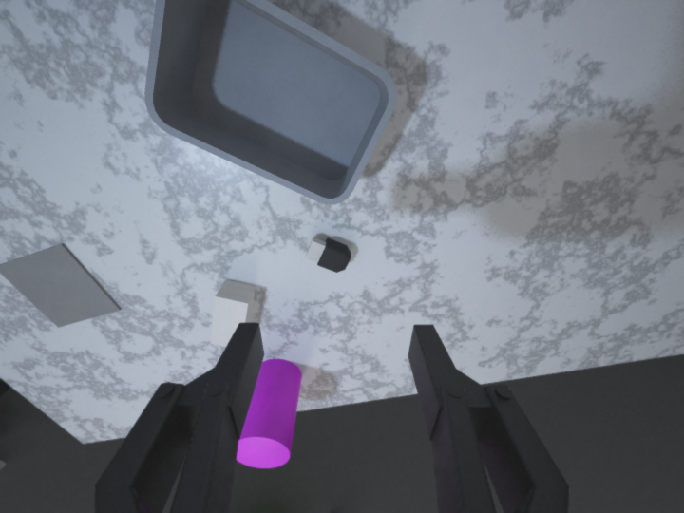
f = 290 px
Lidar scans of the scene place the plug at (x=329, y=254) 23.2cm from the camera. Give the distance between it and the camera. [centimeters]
23.2cm.

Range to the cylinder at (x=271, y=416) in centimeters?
26.2cm.

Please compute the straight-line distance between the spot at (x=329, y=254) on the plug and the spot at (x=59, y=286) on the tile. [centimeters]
25.6cm.

